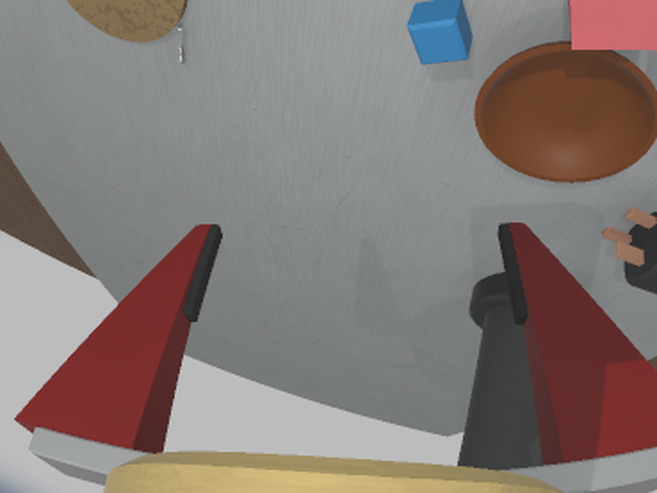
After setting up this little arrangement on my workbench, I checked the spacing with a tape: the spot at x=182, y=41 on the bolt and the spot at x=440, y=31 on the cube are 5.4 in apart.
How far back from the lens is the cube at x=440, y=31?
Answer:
That's 6.4 in.
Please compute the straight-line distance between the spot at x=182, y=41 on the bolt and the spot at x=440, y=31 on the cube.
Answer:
5.4 in, going by the figure you gave.
